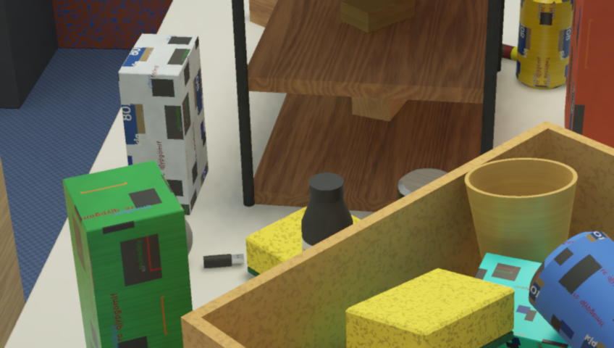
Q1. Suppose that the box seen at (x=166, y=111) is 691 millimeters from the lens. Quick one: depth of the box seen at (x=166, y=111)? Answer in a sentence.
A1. The depth of the box seen at (x=166, y=111) is 691 millimeters.

